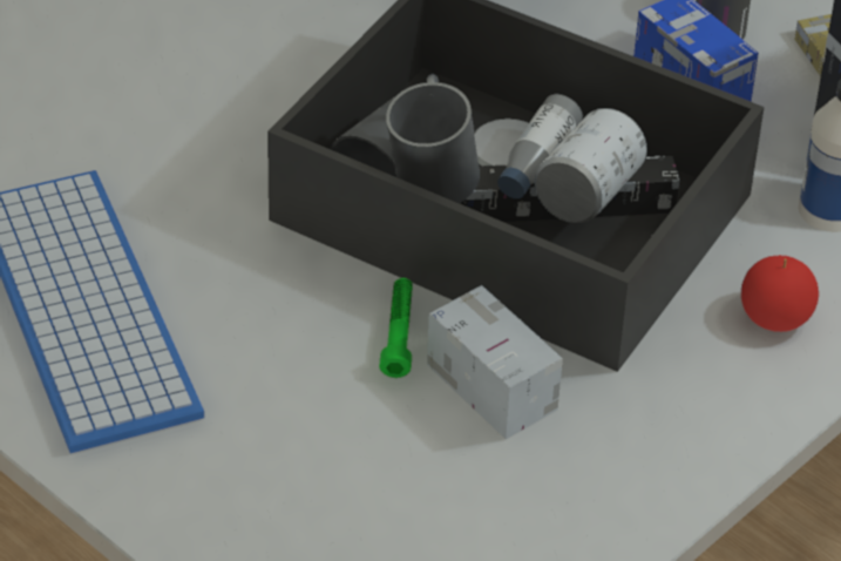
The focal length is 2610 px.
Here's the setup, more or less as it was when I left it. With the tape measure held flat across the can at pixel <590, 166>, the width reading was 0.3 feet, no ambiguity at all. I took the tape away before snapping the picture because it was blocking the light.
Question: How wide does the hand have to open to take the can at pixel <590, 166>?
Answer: Using the given value, 0.3 feet.

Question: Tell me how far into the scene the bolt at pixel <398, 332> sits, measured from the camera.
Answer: It's 10.5 feet away.

